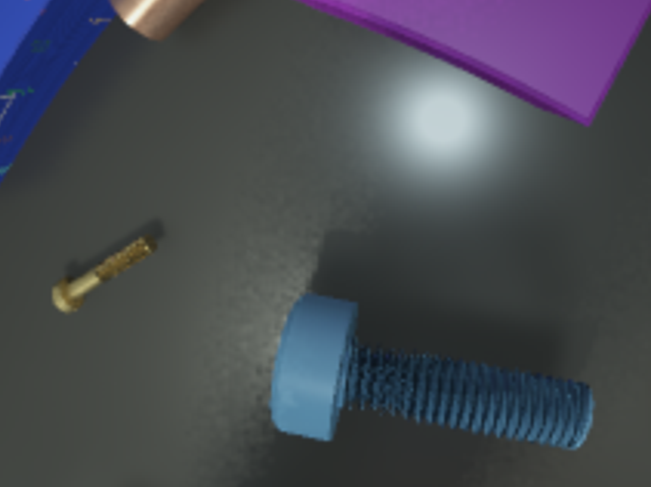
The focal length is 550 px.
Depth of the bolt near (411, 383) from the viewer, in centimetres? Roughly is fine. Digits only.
13

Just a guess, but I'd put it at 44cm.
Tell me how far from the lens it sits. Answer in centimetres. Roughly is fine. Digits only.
13

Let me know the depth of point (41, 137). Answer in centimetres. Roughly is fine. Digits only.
16

